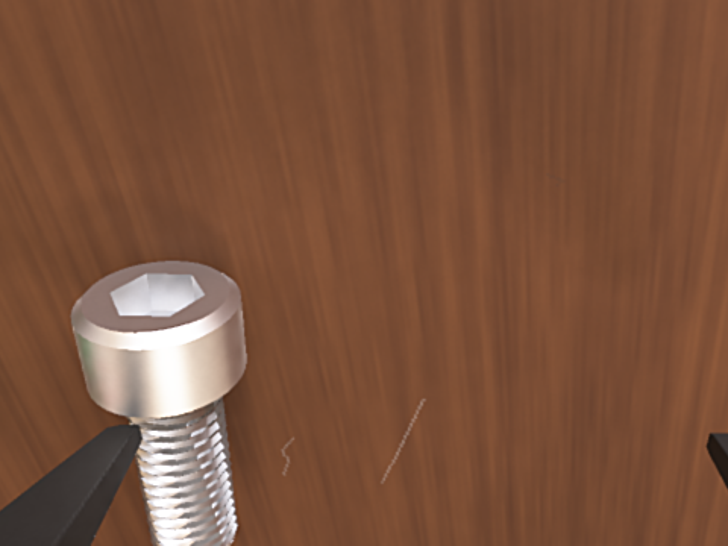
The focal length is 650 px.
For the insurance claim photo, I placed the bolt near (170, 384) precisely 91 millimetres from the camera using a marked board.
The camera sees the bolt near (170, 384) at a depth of 91 millimetres.
